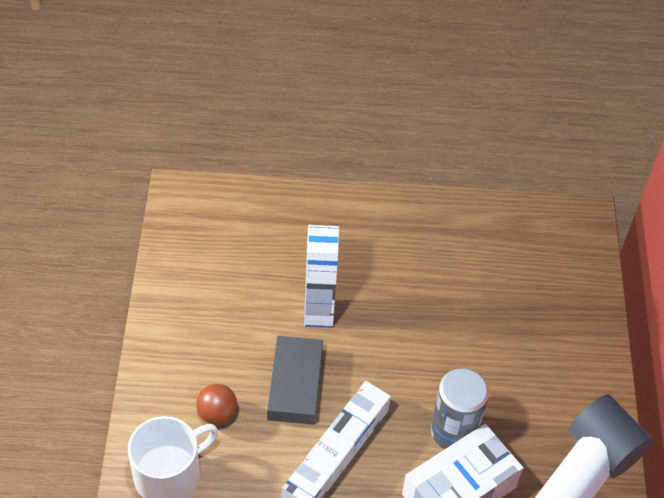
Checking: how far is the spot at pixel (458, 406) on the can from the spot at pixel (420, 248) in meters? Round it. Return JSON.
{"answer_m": 0.4}

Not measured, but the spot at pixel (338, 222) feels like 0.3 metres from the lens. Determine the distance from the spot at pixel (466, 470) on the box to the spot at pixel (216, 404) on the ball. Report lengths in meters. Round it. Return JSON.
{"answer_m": 0.3}

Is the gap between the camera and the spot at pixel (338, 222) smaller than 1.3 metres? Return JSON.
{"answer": false}

